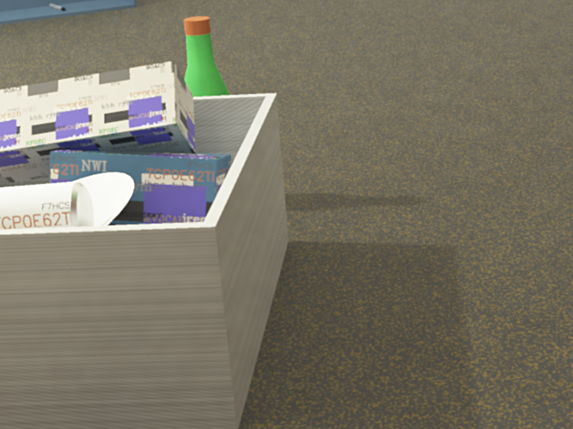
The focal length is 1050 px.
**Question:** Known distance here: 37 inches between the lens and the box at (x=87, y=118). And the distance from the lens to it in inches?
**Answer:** 37 inches

